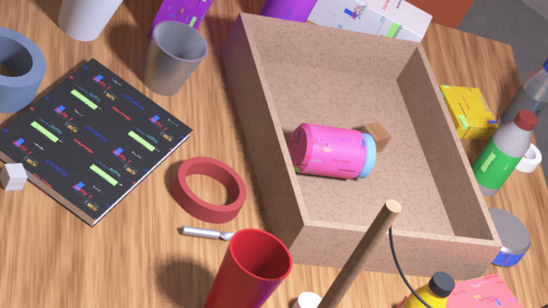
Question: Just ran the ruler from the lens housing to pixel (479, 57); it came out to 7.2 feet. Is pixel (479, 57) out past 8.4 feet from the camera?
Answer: nope

